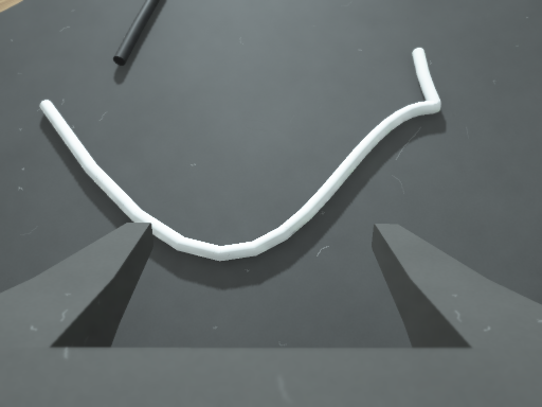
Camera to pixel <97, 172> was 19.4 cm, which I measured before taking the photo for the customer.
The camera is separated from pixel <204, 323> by 16.2 cm.
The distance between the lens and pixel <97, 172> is 19.4 cm.
